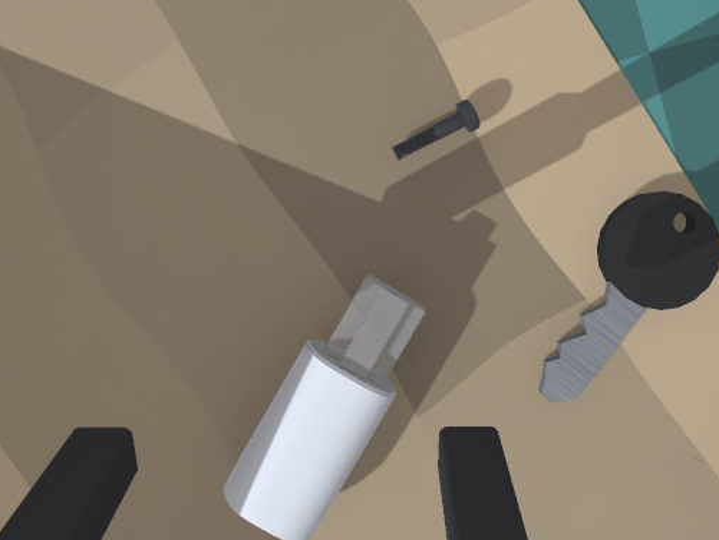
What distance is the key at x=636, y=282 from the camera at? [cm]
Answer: 11.2
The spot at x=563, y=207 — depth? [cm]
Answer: 11.5
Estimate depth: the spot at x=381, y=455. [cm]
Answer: 12
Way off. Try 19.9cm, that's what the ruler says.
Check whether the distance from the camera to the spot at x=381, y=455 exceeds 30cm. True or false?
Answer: false
